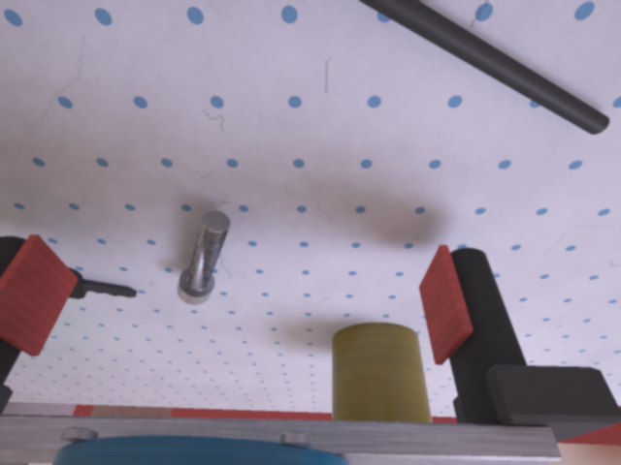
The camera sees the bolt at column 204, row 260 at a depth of 11 centimeters.
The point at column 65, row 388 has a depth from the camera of 27 centimeters.
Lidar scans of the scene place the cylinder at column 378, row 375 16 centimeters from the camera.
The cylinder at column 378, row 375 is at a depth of 16 centimeters.
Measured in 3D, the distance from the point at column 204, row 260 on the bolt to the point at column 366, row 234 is 6 centimeters.
